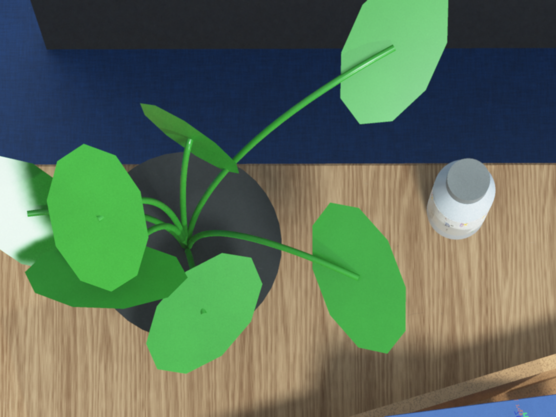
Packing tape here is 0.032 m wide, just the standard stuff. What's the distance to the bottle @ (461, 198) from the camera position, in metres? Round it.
Somewhere near 1.6 m.

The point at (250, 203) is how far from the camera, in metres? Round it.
Looks like 1.6 m.

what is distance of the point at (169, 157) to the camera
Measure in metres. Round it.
The camera is 1.6 m from the point at (169, 157).

